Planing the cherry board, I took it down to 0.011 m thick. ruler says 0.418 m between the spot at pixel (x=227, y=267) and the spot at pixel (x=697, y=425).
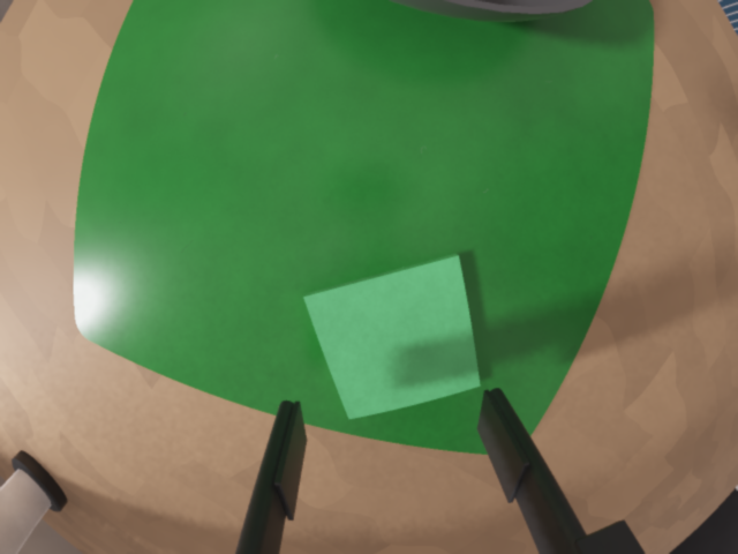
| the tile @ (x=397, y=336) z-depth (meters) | 0.14 |
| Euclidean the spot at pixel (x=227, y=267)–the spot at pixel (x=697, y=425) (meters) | 0.418 |
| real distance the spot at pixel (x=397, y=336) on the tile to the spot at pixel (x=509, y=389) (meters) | 0.071 |
